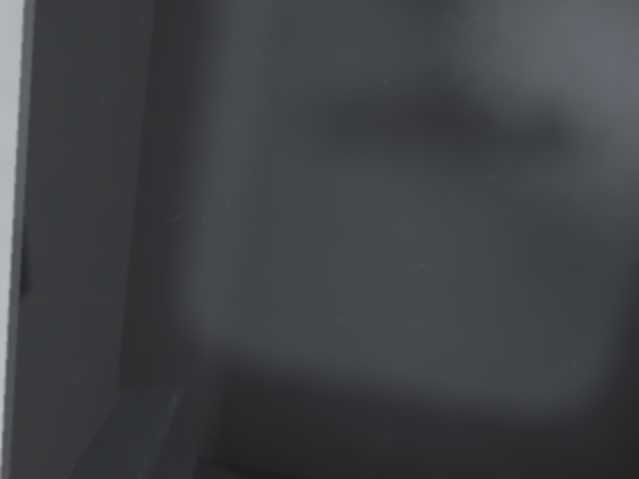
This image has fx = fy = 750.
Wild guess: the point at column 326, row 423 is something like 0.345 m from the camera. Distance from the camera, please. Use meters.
approximately 0.276 m
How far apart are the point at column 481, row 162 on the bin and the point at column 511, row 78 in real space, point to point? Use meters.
approximately 0.028 m
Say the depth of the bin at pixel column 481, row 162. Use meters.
approximately 0.236 m
